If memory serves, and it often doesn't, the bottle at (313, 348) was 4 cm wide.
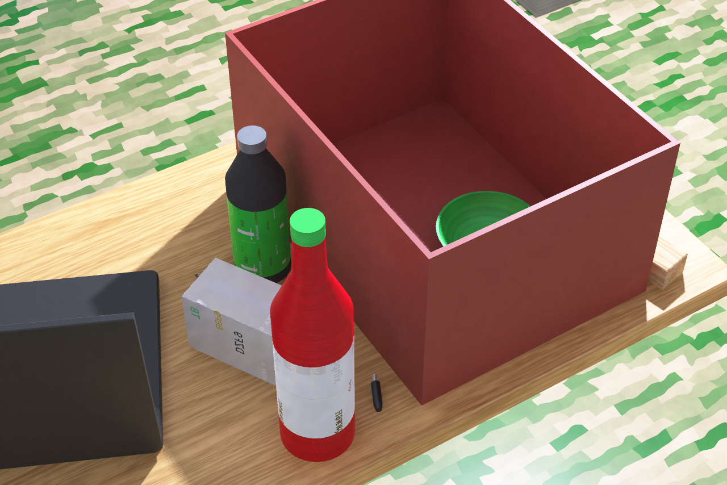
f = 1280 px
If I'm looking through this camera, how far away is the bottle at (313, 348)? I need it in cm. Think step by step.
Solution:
Real size: about 7.4 cm
Endpoints: (272, 335), (353, 334)
Apparent size = sqrt((353 - 272)^2 + (335 - 334)^2) = 81 px
Depth = focal length * real size / apparent size = 1280 * 7.4 / 81 = 116.9 cm
